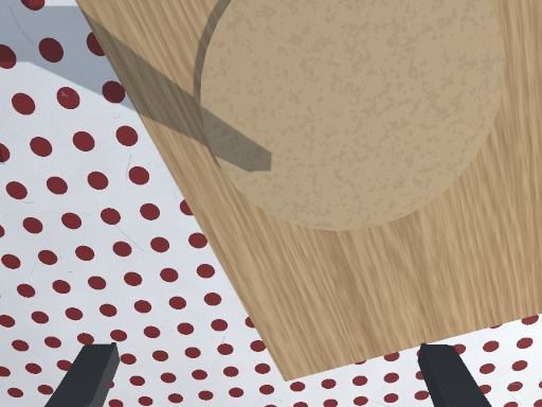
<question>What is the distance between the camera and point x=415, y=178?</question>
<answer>6.5 inches.</answer>
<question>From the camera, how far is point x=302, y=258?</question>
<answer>7.4 inches.</answer>
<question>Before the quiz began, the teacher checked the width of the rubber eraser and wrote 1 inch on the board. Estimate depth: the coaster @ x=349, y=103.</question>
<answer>6 inches.</answer>
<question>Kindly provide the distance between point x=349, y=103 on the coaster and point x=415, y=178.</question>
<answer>1.6 inches.</answer>
